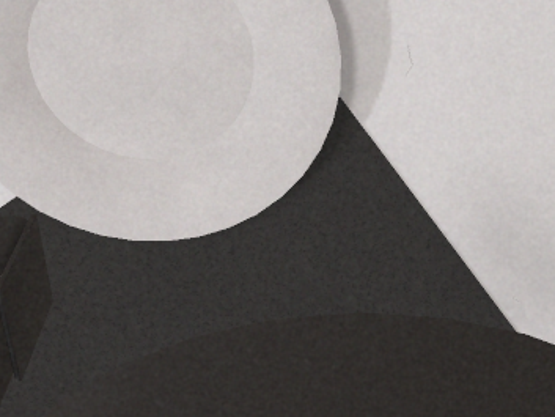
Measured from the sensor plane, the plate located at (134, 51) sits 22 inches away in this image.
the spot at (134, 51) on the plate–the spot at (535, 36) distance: 9 inches
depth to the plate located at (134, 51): 22 inches
